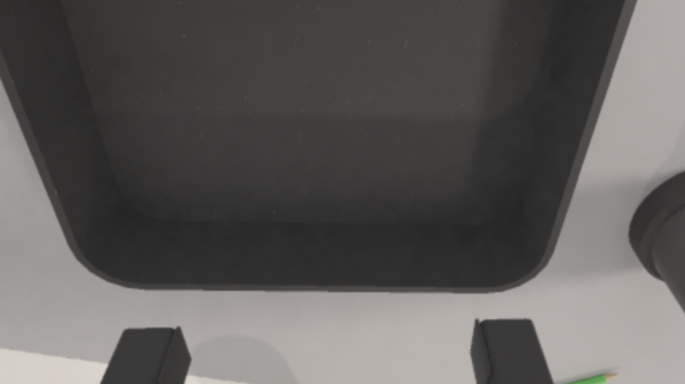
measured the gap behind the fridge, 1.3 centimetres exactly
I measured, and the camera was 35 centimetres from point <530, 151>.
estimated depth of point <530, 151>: 35 centimetres.
